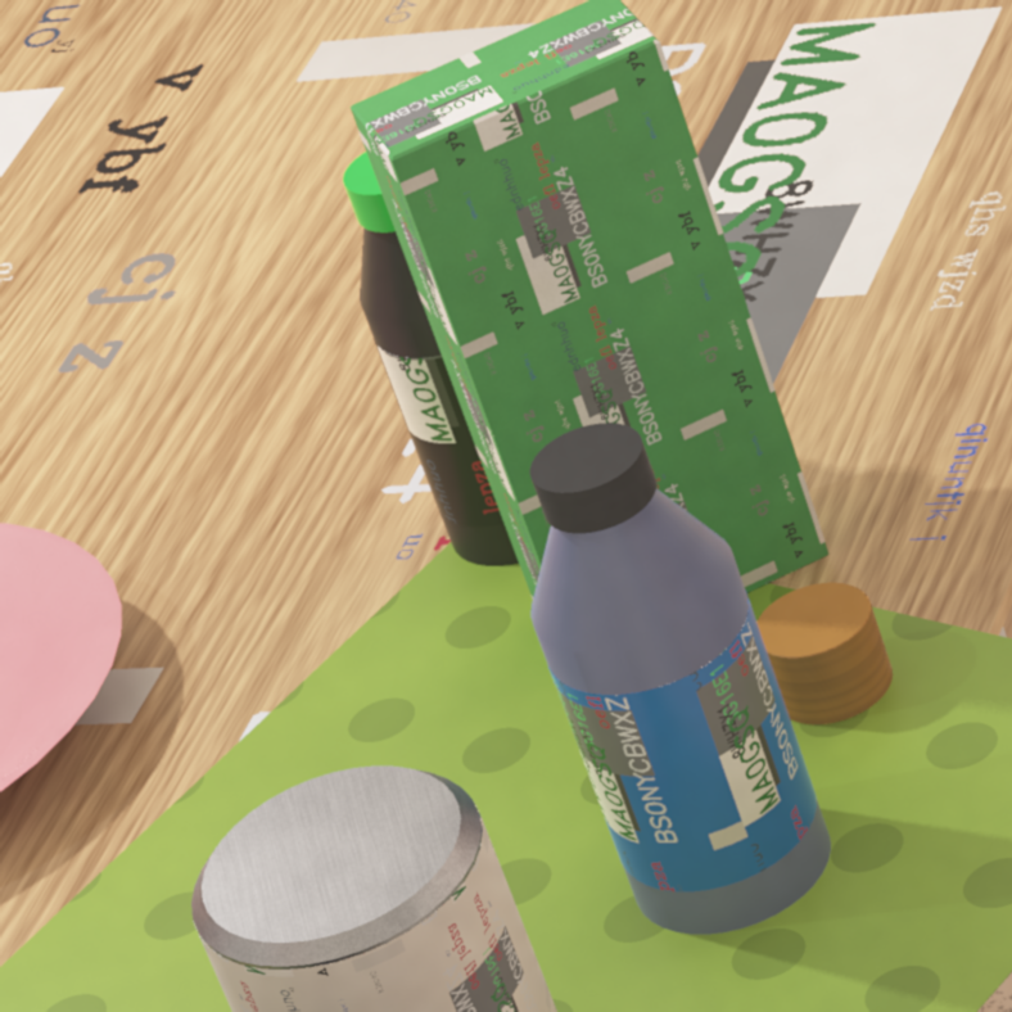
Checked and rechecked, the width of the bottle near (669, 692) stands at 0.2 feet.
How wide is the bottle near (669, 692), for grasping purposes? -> 0.2 feet
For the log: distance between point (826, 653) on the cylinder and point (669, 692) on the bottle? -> About 0.4 feet
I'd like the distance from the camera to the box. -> About 5.4 feet
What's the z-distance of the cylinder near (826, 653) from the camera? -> About 5.3 feet
